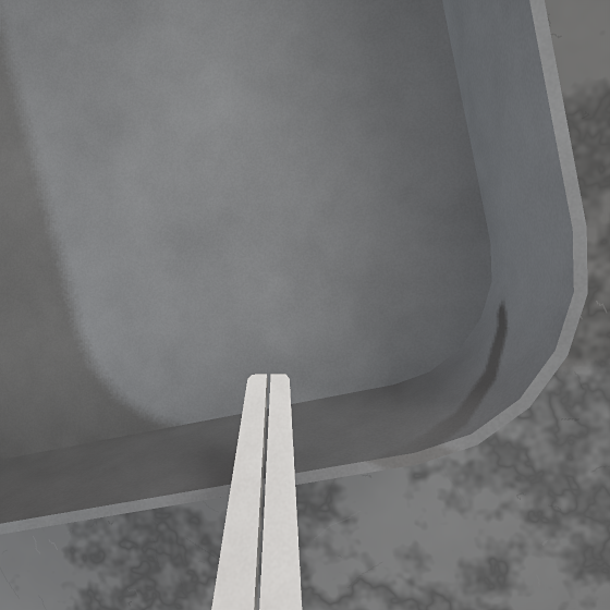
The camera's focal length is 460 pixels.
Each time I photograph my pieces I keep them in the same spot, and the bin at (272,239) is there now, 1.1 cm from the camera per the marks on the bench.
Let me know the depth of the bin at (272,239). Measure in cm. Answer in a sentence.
Roughly 17.9 cm. The 1.1 cm figure must have the wrong number or unit.
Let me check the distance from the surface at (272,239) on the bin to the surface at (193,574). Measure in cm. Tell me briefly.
About 14.7 cm.
